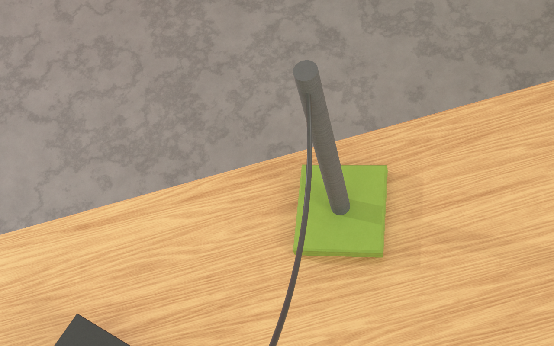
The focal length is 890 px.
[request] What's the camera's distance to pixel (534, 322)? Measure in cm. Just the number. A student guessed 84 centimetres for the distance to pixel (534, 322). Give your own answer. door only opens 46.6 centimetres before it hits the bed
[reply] 78.9
